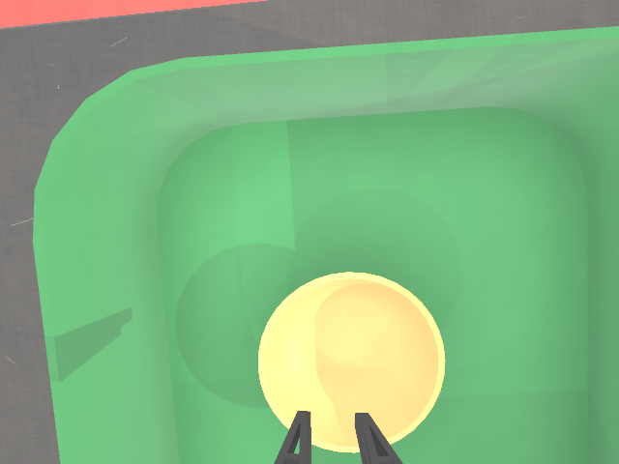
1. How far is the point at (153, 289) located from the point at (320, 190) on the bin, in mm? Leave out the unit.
99
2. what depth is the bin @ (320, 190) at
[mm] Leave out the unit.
204
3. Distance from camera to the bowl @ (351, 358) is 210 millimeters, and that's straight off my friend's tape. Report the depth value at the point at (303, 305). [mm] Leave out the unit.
199
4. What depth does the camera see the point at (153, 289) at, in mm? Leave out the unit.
201
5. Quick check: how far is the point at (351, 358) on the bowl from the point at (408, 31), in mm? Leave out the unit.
174
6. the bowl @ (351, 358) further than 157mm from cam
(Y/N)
Y.
